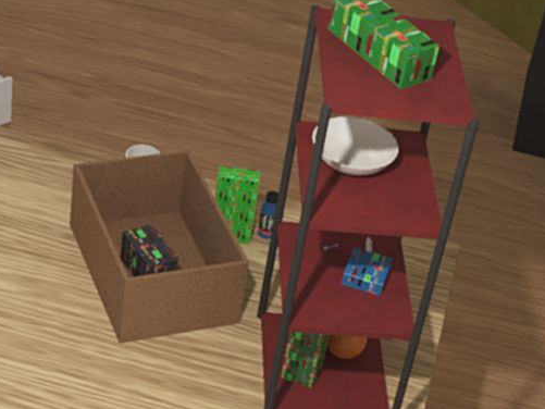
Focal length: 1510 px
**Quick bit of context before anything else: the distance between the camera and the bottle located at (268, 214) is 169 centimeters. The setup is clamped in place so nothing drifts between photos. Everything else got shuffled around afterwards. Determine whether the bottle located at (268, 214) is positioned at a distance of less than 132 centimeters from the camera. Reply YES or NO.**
NO.

